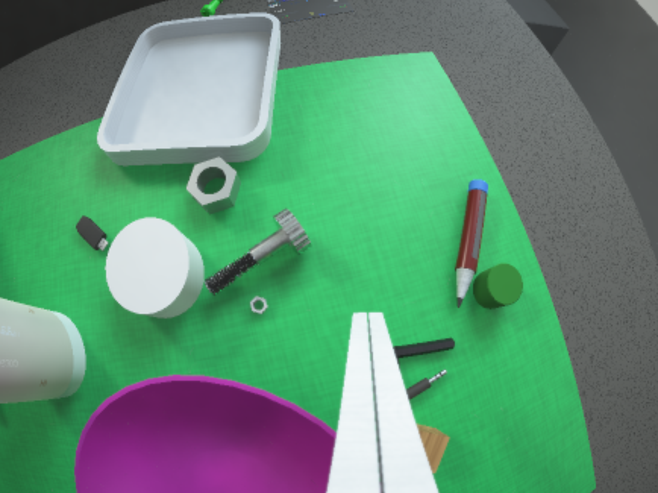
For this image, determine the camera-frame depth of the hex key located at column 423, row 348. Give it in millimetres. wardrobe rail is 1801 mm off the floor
It's roughly 200 mm from the lens.
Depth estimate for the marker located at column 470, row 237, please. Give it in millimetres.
Its depth is about 213 mm.
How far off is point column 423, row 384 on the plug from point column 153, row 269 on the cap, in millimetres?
~177 mm
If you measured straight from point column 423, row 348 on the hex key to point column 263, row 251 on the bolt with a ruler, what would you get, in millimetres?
116 mm or so.
